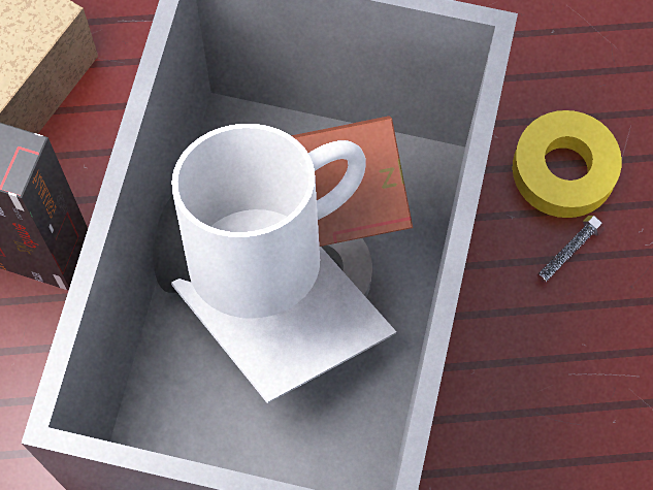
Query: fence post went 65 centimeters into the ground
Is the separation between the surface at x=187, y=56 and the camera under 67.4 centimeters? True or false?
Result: false
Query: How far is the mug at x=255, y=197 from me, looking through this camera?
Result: 78.3 centimeters
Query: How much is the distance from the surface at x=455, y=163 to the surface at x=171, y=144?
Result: 19.9 centimeters
